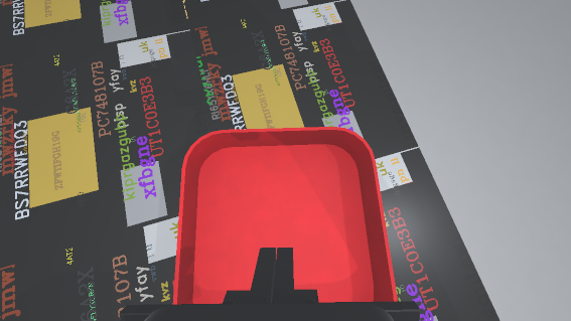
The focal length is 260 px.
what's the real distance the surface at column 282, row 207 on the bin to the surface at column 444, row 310 22.4cm.
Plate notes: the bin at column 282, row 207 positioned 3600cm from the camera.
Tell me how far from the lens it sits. About 32.3cm, going by the photo. Is 3600cm a typo?
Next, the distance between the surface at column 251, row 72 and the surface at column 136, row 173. 20.7cm.
